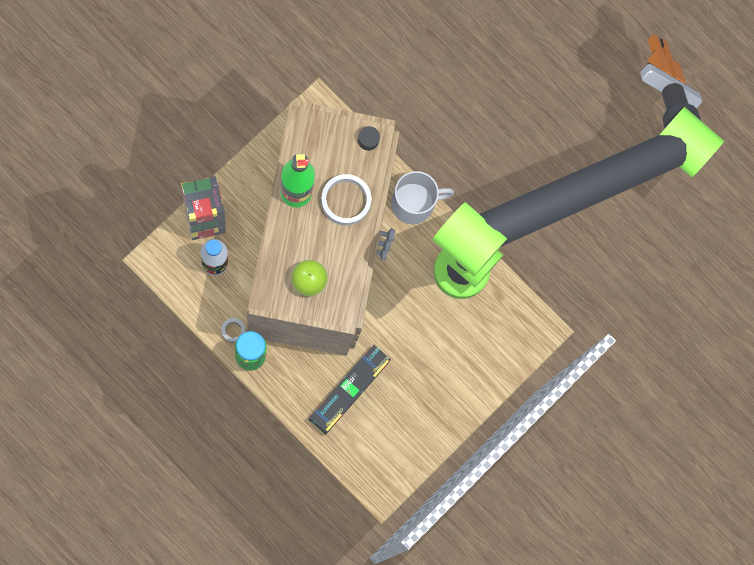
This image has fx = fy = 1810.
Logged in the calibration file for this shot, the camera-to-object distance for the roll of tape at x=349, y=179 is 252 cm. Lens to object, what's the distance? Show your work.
Depth ~ 252.0 cm (your figure)
There's nothing to calculate: the depth is 252.0 cm.
